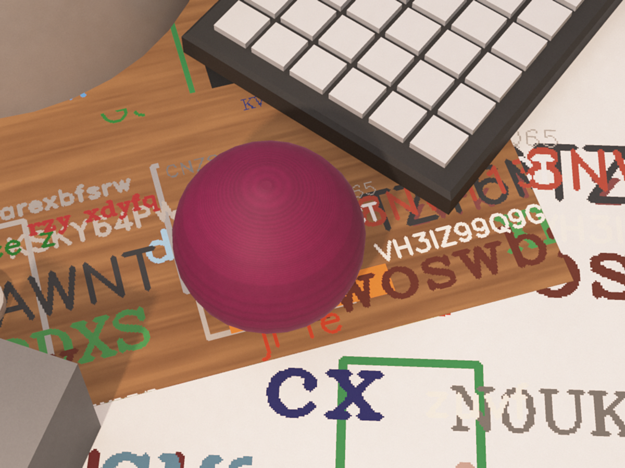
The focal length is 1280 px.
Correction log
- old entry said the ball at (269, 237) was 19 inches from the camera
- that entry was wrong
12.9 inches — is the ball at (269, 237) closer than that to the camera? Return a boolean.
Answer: false
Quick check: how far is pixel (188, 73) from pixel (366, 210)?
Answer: ~3.8 inches
